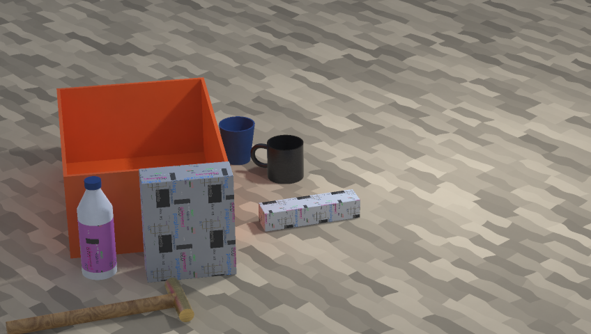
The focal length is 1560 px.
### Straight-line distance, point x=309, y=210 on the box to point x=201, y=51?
They're about 0.91 metres apart.

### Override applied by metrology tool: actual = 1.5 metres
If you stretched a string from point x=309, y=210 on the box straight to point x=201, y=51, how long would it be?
1.5 metres, as you mentioned.

